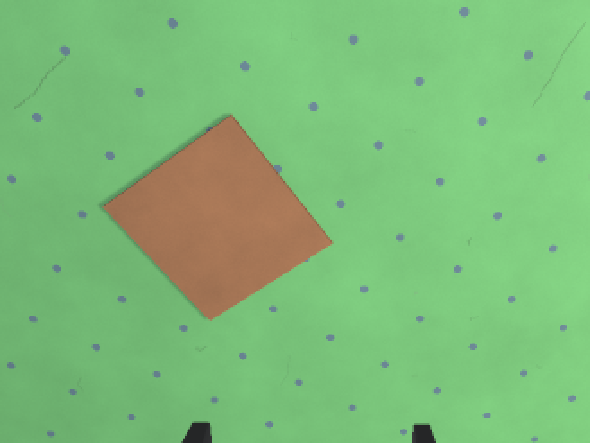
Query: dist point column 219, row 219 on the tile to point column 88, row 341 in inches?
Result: 4.2
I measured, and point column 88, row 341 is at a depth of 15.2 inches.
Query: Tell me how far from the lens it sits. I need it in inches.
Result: 15.2
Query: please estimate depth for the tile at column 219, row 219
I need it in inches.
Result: 13.7
